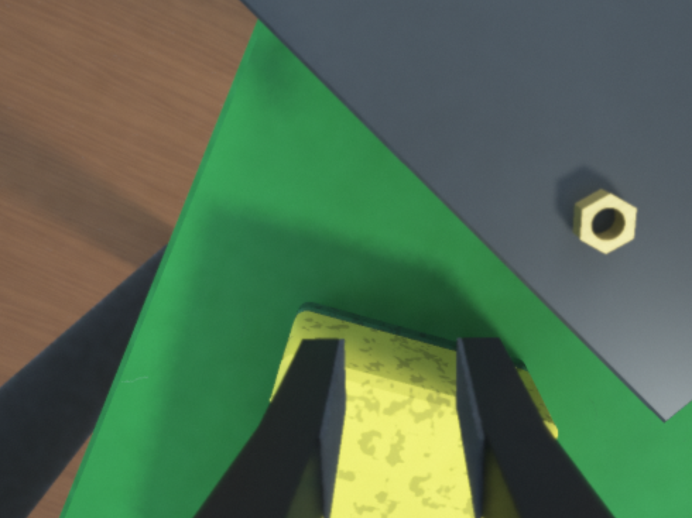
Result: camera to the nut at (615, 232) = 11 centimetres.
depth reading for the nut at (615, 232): 11 centimetres
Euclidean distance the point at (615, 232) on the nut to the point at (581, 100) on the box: 2.4 centimetres
